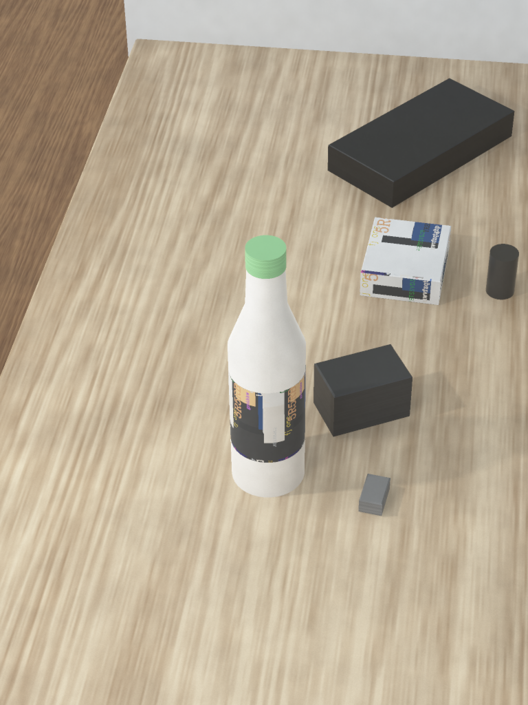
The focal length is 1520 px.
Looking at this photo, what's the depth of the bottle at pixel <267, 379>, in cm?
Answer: roughly 114cm
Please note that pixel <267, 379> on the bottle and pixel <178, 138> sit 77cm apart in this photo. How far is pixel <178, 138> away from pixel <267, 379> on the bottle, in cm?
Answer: 77cm
